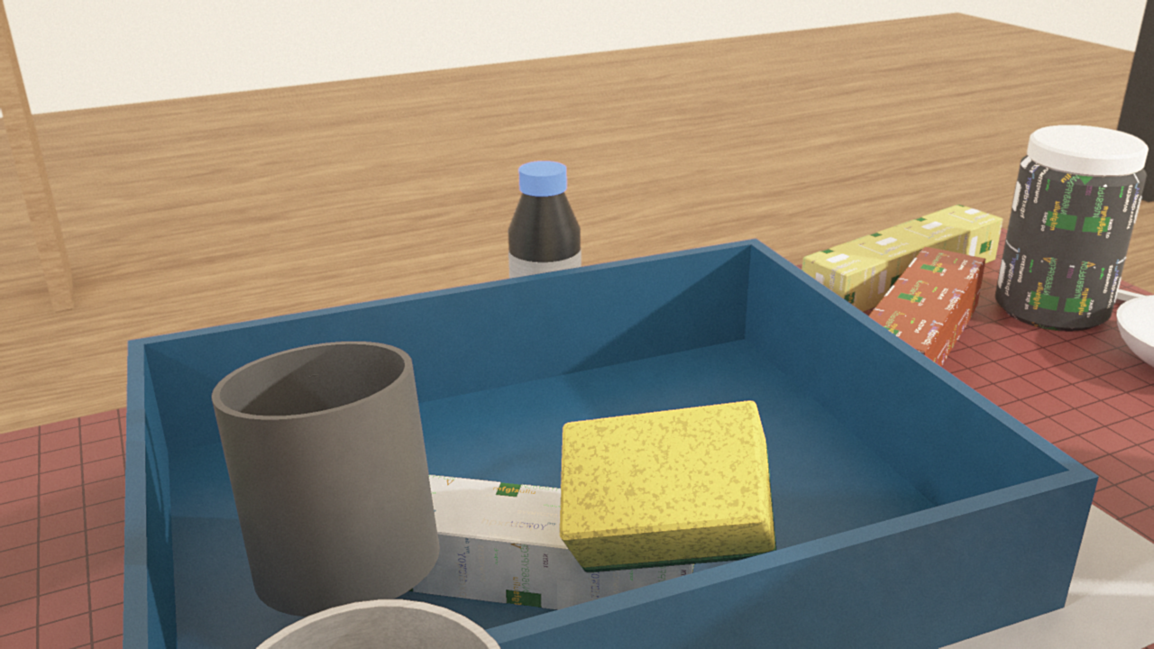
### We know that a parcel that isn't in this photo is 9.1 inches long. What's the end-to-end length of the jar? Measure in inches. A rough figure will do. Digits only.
6

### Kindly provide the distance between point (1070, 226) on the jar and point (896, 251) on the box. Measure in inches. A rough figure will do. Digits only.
5

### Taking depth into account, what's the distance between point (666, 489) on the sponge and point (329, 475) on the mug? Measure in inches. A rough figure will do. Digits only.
5

